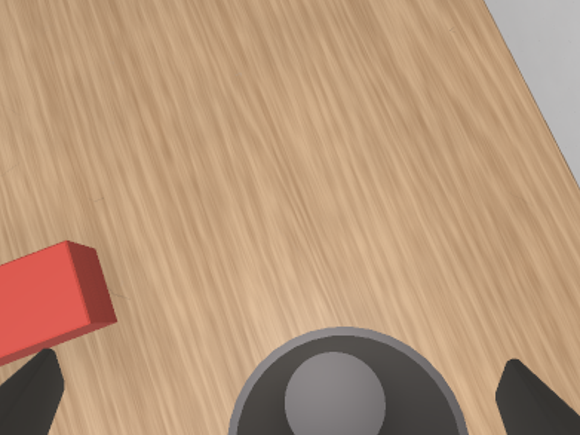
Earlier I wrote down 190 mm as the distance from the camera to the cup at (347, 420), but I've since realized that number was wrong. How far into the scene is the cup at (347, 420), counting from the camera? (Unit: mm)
257

